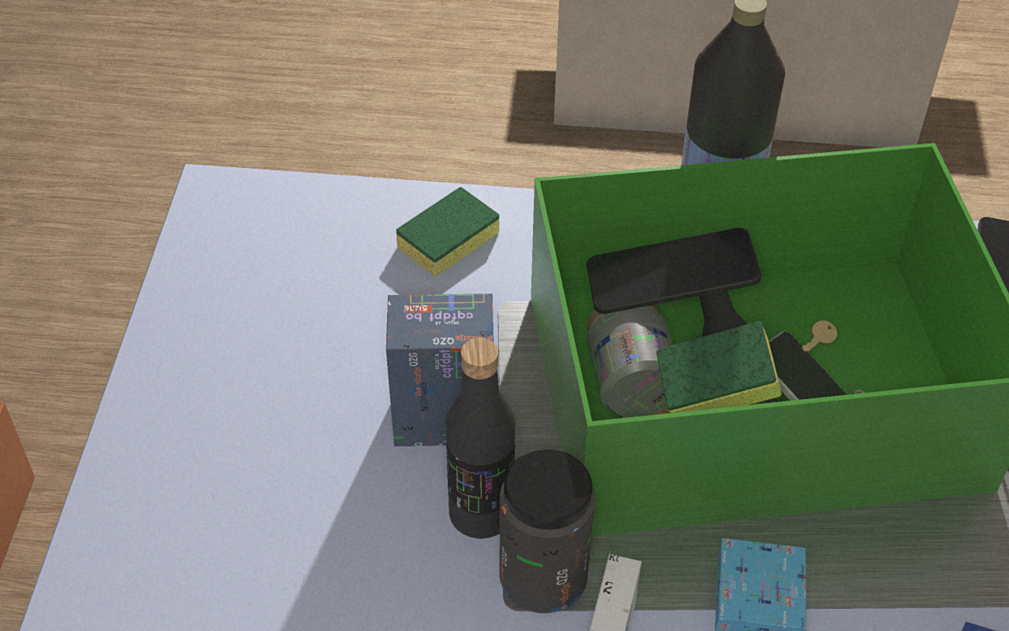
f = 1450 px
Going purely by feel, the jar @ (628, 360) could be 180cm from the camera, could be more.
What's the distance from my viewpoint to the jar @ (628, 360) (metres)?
It's 1.32m away.
